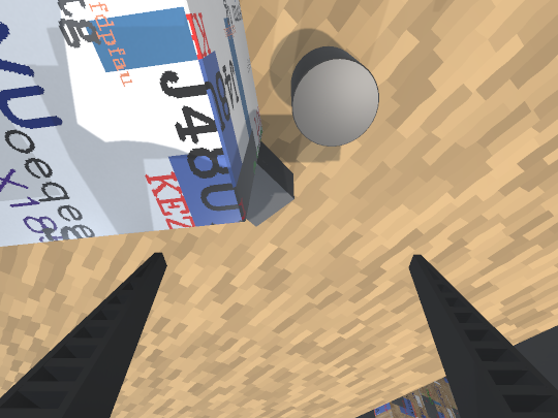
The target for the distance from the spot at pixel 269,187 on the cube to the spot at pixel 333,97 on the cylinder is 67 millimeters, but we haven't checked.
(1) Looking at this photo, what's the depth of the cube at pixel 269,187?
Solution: approx. 153 millimeters
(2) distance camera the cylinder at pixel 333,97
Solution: approx. 118 millimeters
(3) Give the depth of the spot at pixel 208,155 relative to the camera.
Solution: approx. 82 millimeters
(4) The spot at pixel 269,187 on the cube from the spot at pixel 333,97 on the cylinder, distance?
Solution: approx. 57 millimeters
